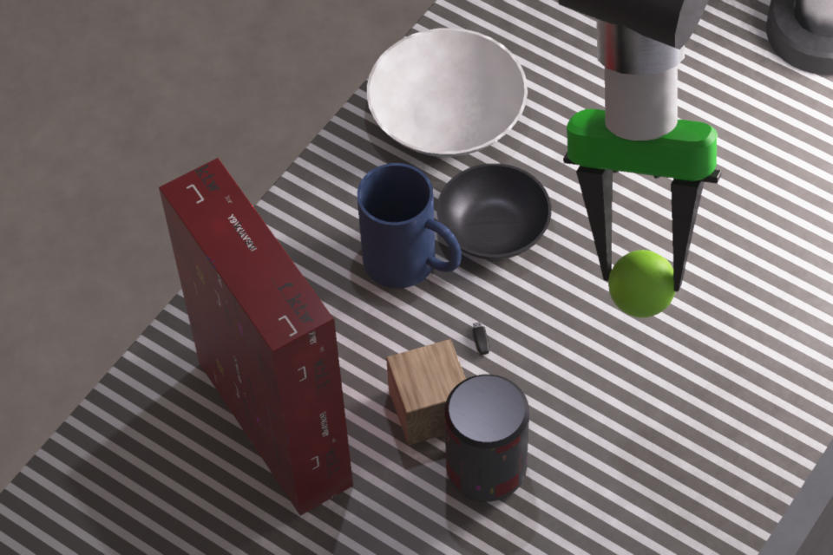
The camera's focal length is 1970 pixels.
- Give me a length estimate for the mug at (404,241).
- 0.12 m
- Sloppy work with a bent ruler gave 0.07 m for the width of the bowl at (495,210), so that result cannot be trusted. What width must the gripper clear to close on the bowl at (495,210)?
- 0.1 m
